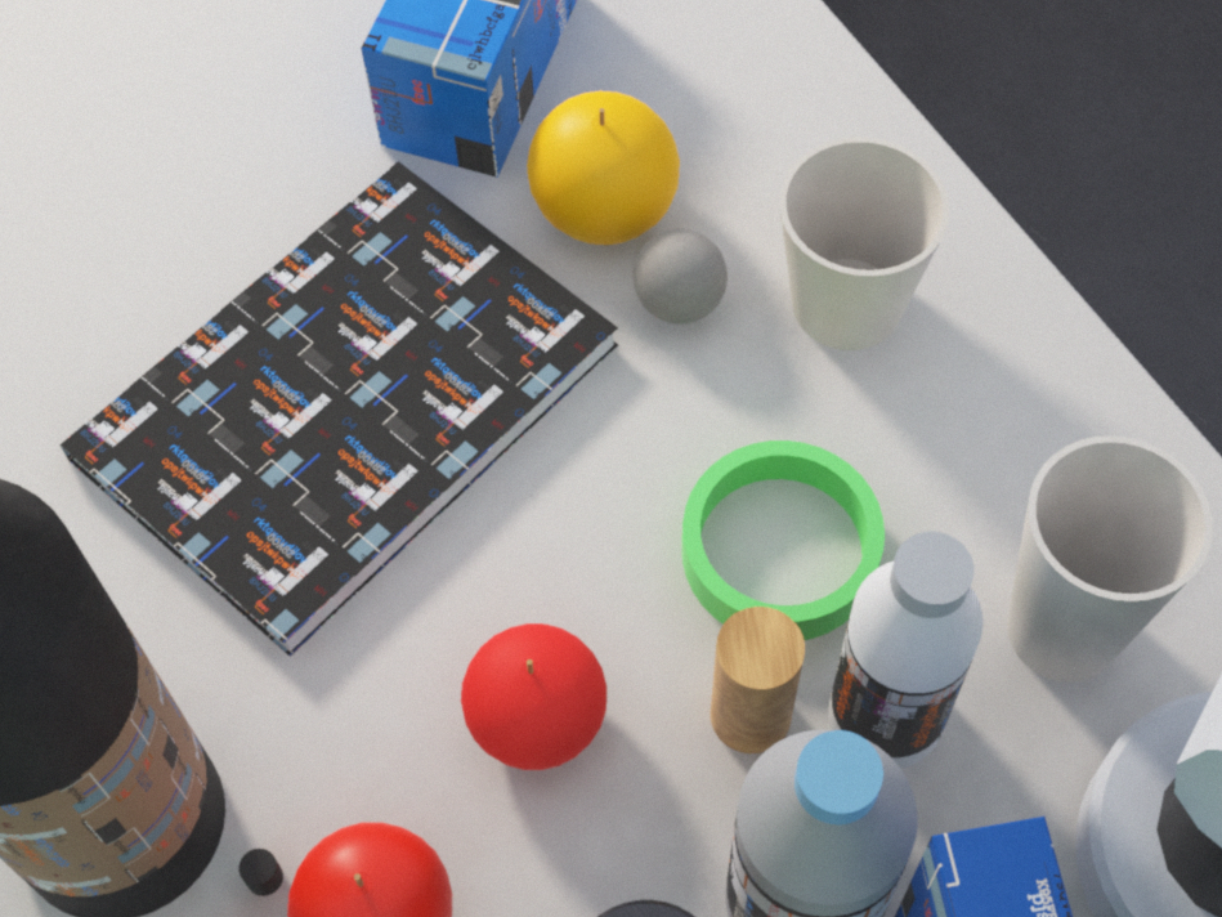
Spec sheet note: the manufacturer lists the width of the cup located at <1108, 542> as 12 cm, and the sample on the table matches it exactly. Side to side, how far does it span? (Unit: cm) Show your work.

True size = 12.0 cm (your figure)
So the width is 12.0 cm.
